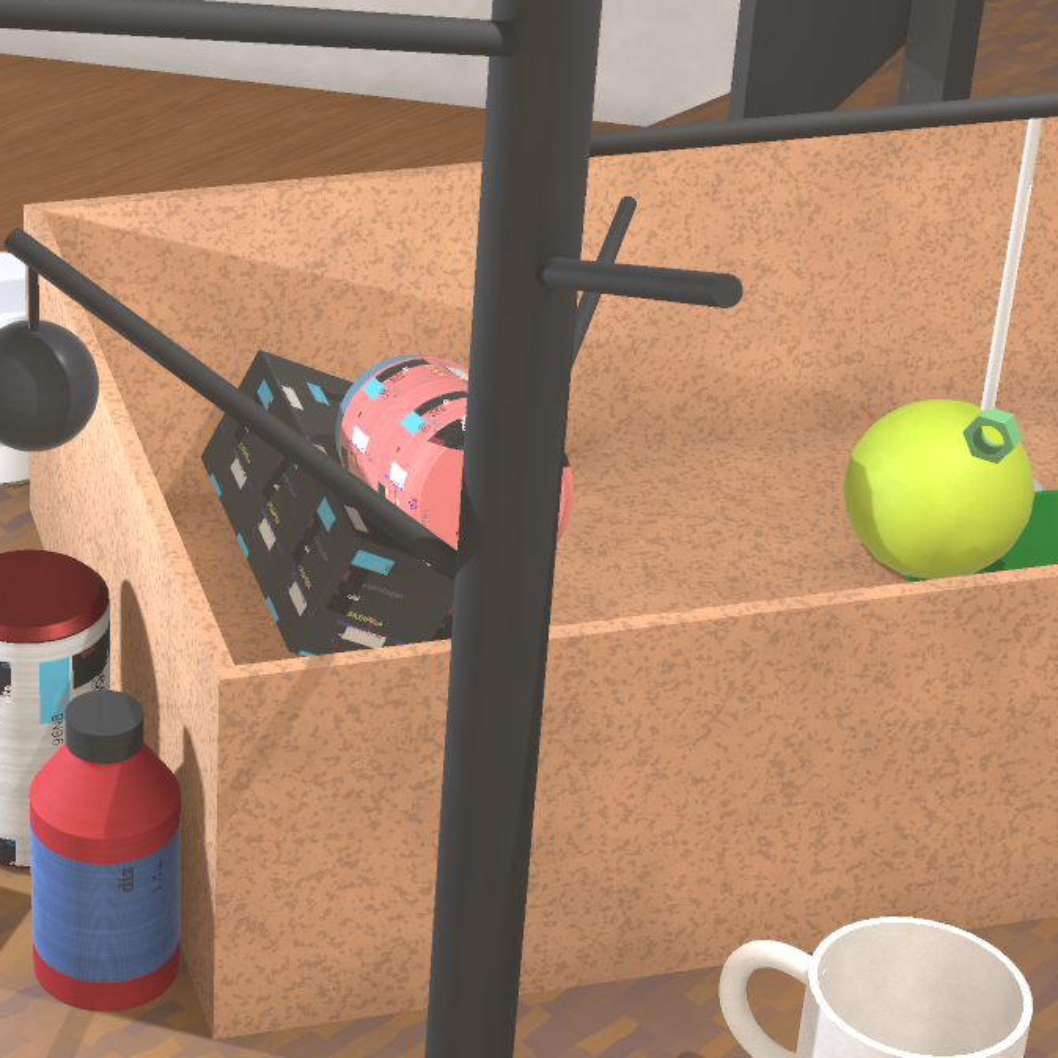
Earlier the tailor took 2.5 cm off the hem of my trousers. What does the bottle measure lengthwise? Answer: Estimated 13.1 cm.
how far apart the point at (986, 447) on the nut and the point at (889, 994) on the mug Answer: That's roughly 34.7 cm.
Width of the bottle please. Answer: 5.7 cm, roughly.
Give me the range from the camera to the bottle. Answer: That's 111.4 cm.
